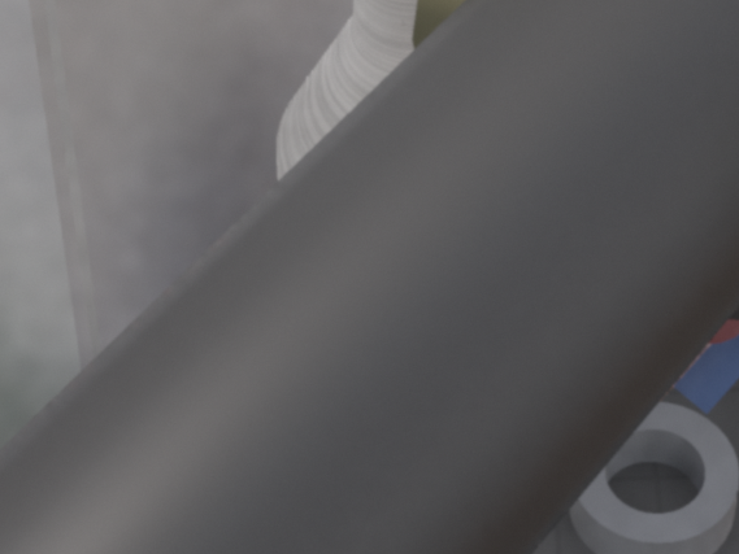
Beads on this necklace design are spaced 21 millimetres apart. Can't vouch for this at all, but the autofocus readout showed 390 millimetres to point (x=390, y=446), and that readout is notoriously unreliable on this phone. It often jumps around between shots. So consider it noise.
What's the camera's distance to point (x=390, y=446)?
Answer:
508 millimetres.
